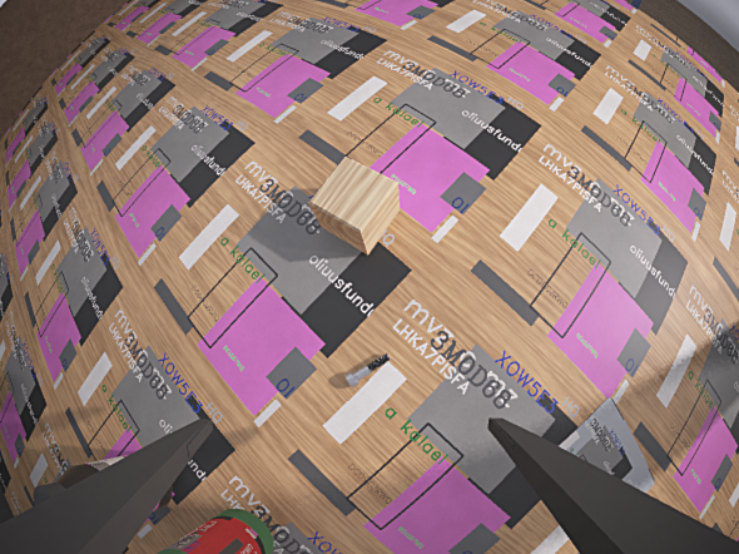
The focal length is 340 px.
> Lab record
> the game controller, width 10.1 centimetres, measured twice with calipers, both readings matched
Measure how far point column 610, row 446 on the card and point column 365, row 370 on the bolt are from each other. Approximately 17.2 centimetres
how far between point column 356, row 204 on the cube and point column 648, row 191 Approximately 23.7 centimetres
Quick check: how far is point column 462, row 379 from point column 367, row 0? Approximately 38.9 centimetres
